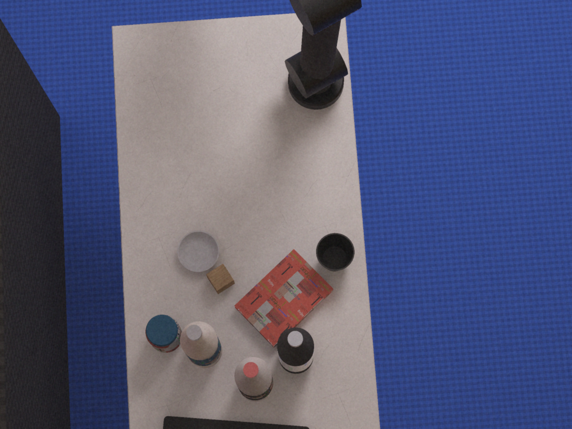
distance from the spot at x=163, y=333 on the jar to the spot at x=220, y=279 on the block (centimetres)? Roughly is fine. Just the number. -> 18
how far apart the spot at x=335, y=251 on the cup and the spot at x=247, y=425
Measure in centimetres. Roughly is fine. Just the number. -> 43
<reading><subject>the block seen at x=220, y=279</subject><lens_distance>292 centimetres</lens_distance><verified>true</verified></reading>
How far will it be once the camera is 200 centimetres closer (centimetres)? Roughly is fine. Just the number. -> 92
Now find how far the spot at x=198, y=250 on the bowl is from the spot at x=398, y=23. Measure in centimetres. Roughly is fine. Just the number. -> 117
